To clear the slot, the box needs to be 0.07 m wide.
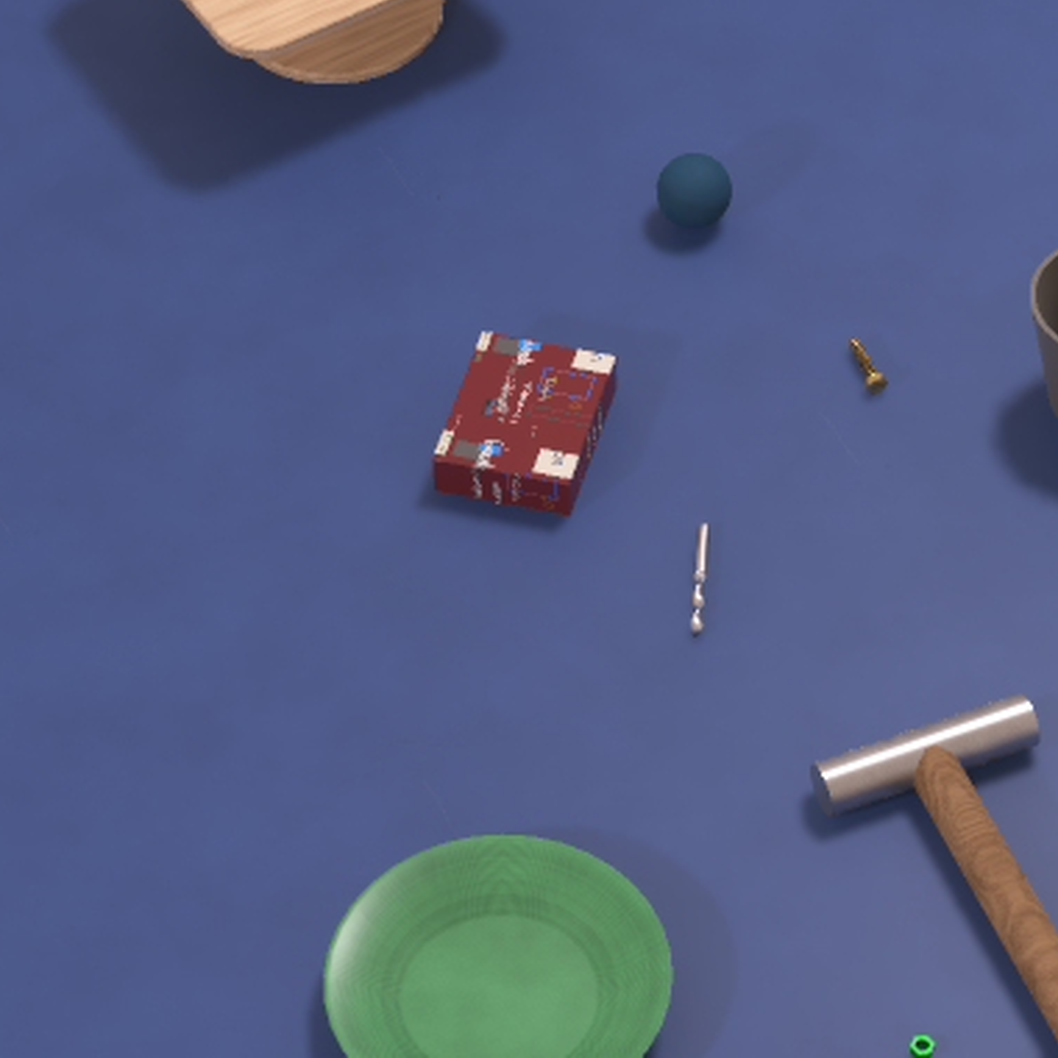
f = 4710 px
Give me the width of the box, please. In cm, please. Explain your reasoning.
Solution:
Distance: about 241.4 cm
Endpoints: (457, 398), (593, 448)
Apparent size = sqrt((593 - 457)^2 + (448 - 398)^2) = 145 px
Real size = distance * apparent size / focal length = 241.4 * 145 / 4710 = 7.4 cm
